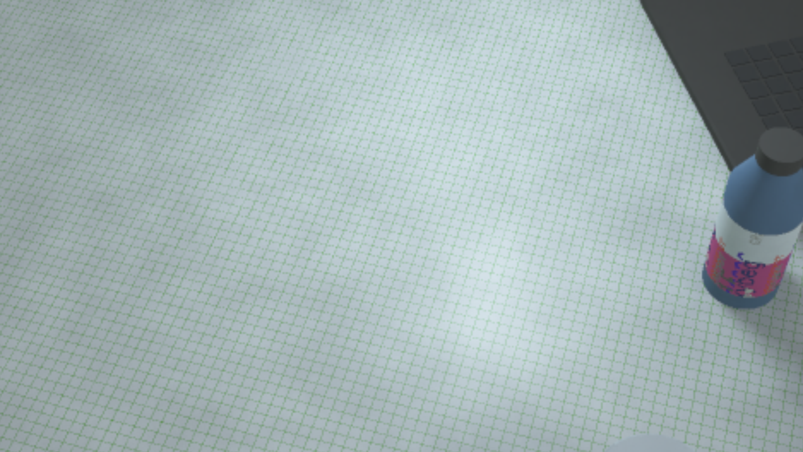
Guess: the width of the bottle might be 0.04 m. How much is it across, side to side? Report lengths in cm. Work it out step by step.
Depth ~ 82.7 cm
Endpoints: (721, 205), (799, 231)
Size in pixels = sqrt((799 - 721)**2 + (231 - 205)**2) = 82 px
Focal length ~ 1260 px
Physical size = depth * size in pixels / focal length = 82.7 * 82 / 1260 = 5.4 cm
